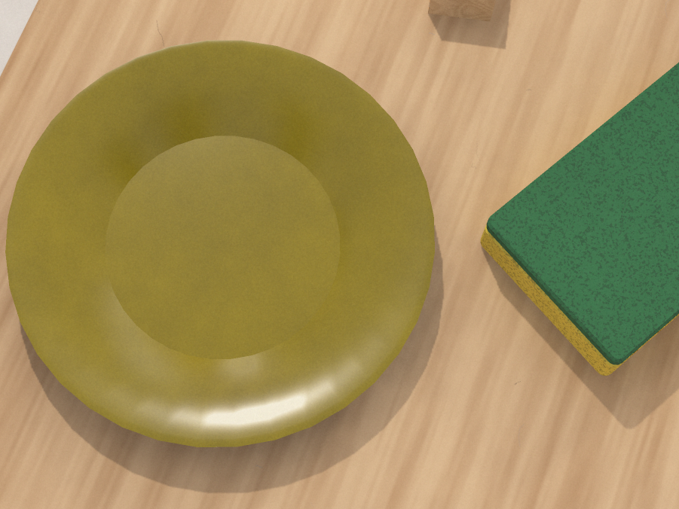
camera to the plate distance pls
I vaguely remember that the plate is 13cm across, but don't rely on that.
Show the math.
Real span ≈ 15.6 cm
Endpoints: (6, 243), (434, 243)
Span in pixels = 434 − 6 = 428 px
Focal length ≈ 1320 px
Depth = focal length × real span ÷ span in pixels = 1320 × 15.6 ÷ 428 = 48.1 cm
